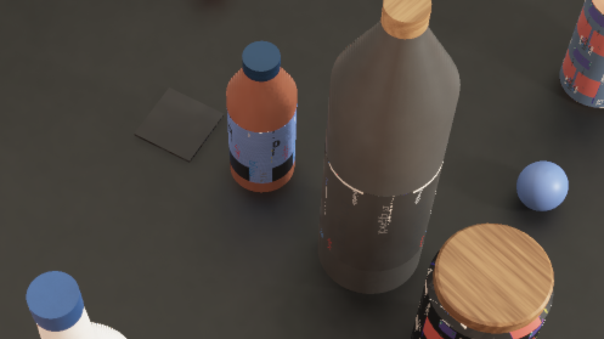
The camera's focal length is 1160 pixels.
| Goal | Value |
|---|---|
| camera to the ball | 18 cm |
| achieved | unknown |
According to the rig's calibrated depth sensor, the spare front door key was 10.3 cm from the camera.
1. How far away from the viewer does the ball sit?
97.3 cm
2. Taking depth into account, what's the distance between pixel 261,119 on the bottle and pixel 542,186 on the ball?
24.6 cm
